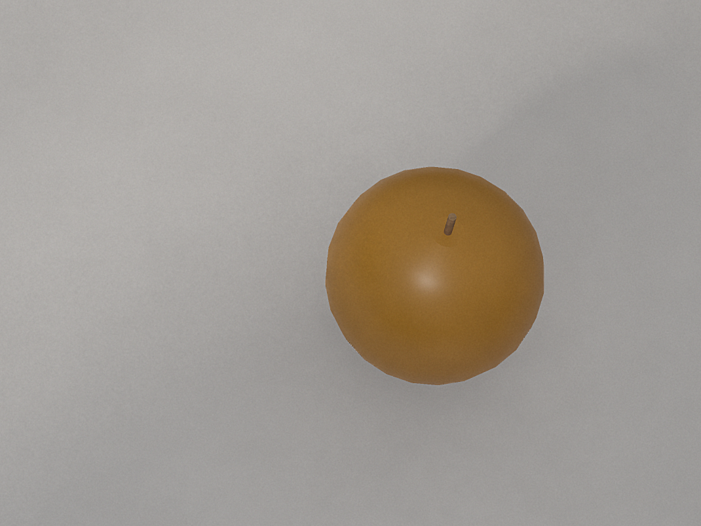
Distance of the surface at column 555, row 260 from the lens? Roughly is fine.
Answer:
47 cm
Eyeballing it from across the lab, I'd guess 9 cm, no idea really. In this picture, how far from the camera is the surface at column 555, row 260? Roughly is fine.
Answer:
47 cm
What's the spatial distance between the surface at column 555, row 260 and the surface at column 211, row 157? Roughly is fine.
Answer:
13 cm
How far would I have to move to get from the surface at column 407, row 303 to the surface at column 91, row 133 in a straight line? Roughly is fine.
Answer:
15 cm
